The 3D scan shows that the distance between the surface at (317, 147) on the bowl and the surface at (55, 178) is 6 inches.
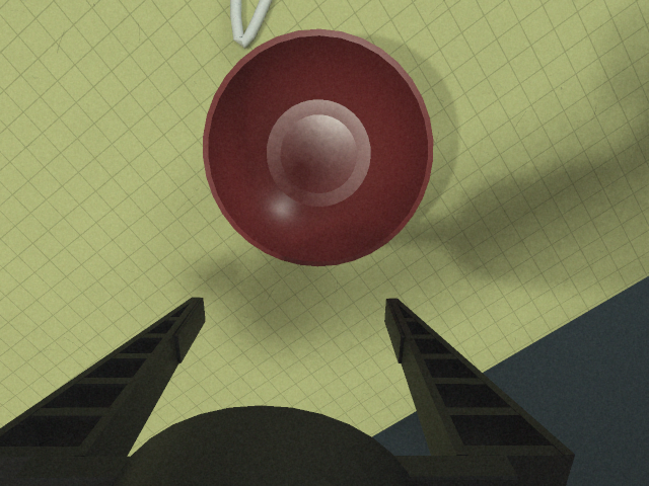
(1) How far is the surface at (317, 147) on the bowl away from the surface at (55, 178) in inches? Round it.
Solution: 6 inches
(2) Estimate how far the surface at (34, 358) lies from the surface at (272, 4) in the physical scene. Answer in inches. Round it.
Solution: 10 inches
